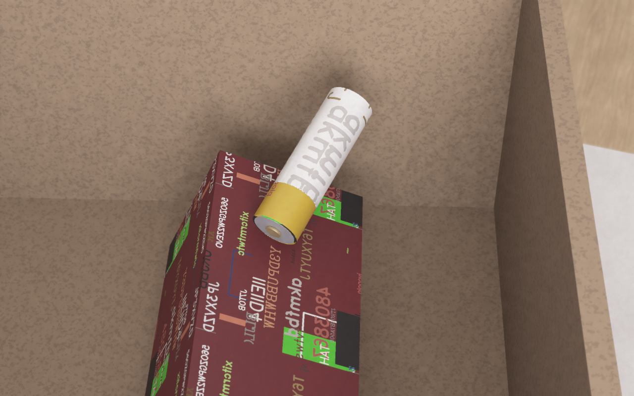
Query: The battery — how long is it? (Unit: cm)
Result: 7.3 centimeters
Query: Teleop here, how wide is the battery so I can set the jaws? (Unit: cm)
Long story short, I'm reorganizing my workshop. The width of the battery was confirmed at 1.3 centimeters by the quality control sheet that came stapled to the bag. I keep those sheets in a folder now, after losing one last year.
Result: 1.3 centimeters
